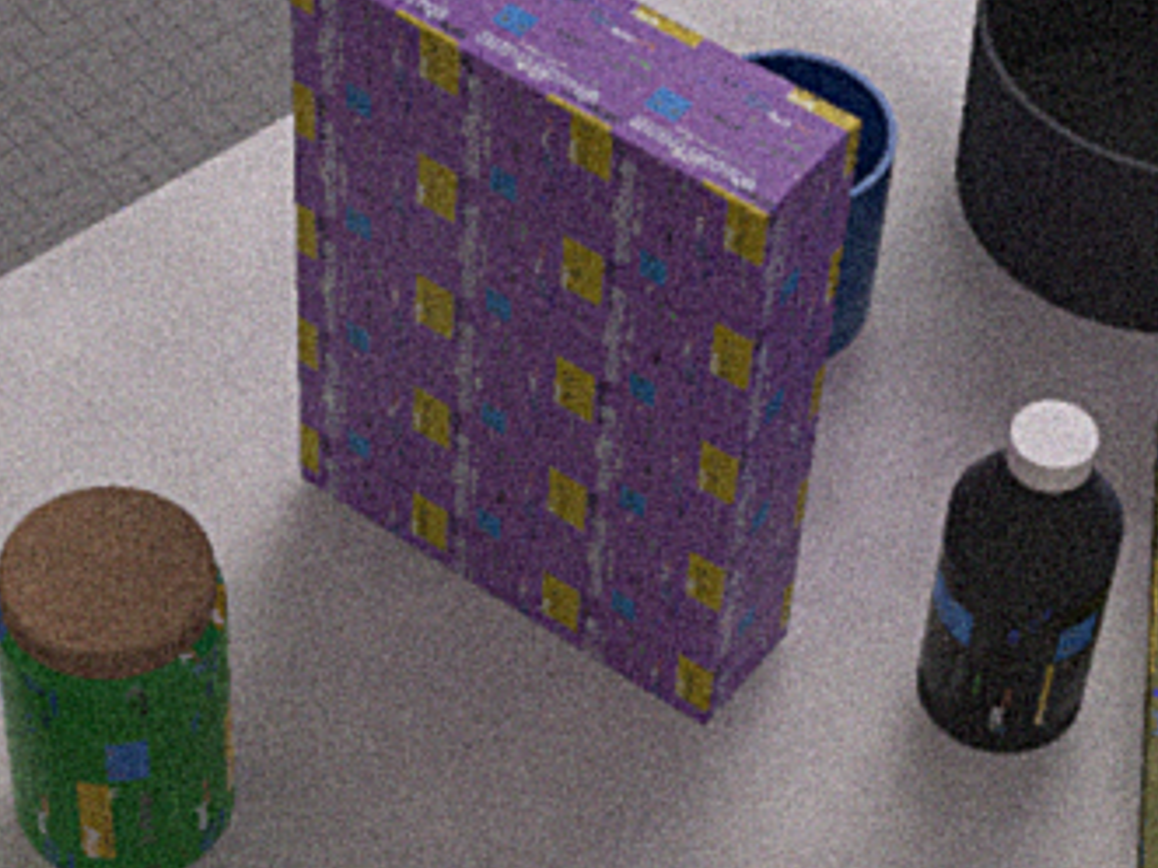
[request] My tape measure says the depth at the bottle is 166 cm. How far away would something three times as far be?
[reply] 498 cm
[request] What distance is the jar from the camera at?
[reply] approx. 160 cm
